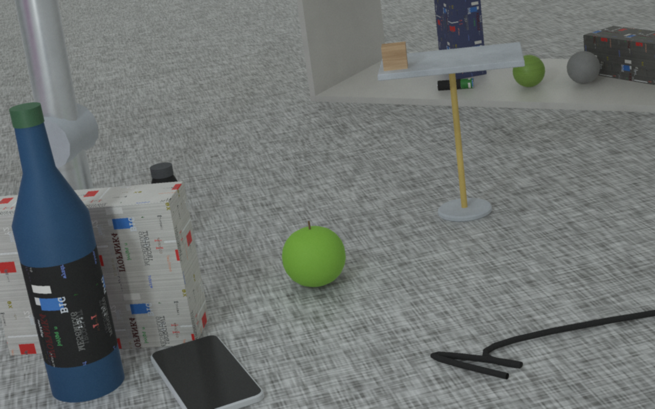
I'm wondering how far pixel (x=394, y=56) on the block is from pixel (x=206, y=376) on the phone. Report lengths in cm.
48.5 cm

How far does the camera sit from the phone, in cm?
113.9 cm

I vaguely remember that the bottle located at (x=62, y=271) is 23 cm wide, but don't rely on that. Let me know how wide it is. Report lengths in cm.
7.4 cm

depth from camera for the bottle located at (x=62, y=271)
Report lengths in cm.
109.1 cm

